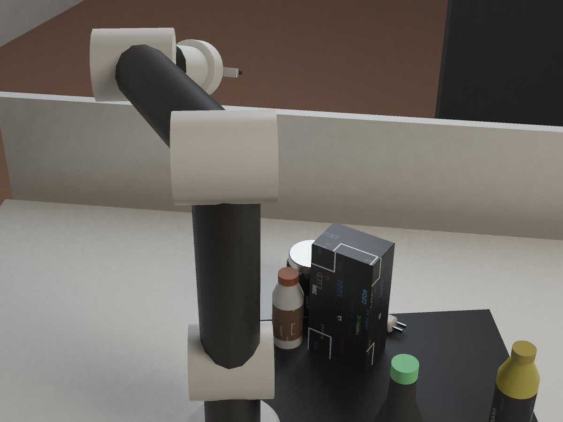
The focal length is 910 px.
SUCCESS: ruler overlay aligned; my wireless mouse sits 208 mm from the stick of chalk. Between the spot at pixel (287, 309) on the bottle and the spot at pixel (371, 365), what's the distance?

146 mm

